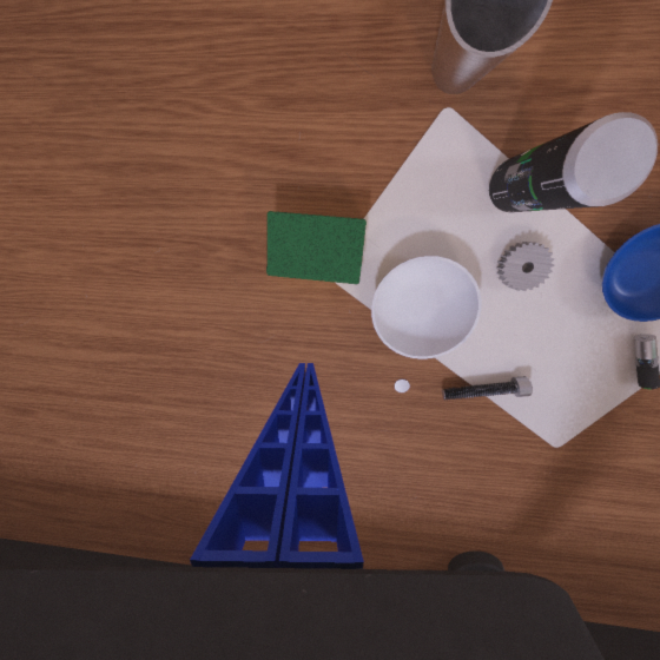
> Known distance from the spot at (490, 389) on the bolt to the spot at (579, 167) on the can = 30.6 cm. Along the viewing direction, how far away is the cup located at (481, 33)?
31.6 cm
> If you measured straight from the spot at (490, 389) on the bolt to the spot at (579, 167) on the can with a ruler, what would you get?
30.6 cm
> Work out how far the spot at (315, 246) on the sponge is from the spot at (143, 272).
28.4 cm
